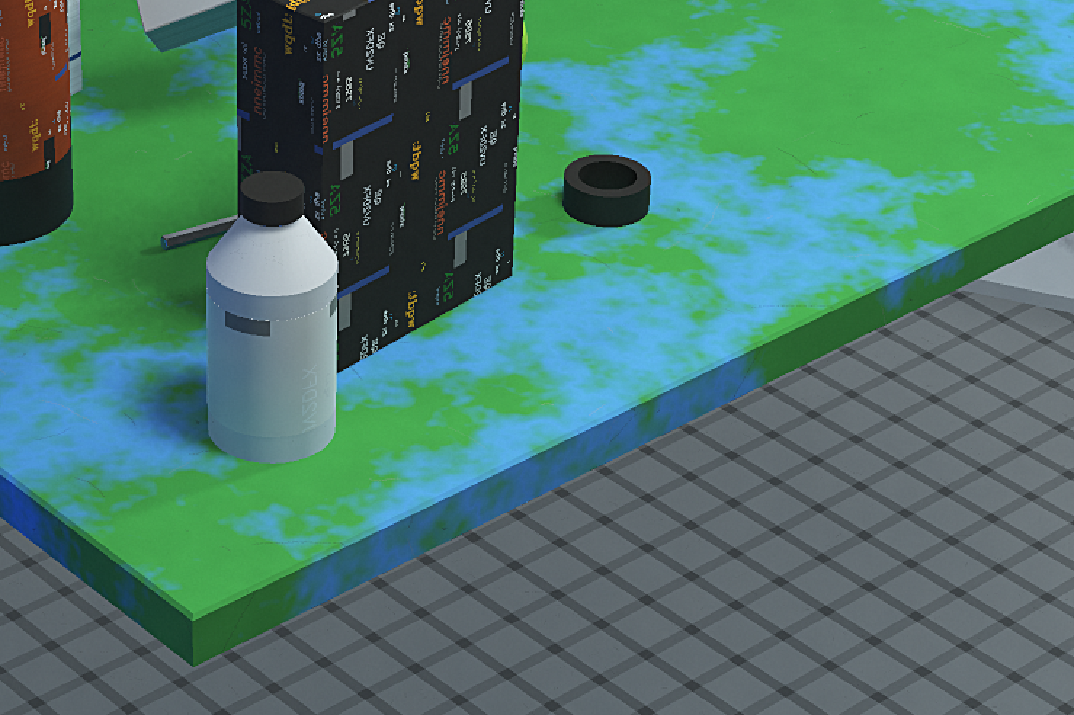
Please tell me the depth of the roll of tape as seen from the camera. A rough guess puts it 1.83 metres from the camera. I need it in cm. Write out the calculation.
Real size ≈ 4.6 cm
Edges: (564, 190), (648, 190)
Size in the image = 648 − 564 = 84 px
Focal length ≈ 3330 px
Depth = focal length × real size ÷ size in the image = 3330 × 4.6 ÷ 84 = 182.4 cm
